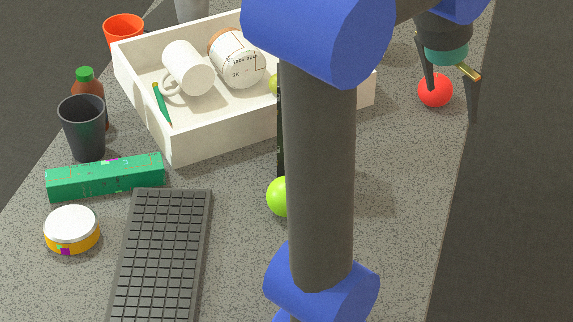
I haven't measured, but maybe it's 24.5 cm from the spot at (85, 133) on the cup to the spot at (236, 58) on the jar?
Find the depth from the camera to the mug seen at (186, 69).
Its depth is about 167.5 cm.
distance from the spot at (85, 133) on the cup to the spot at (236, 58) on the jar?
Roughly 31.8 cm.
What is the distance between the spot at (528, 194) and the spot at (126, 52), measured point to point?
That's roughly 121.8 cm.
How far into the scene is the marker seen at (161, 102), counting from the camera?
Somewhere near 171.6 cm.
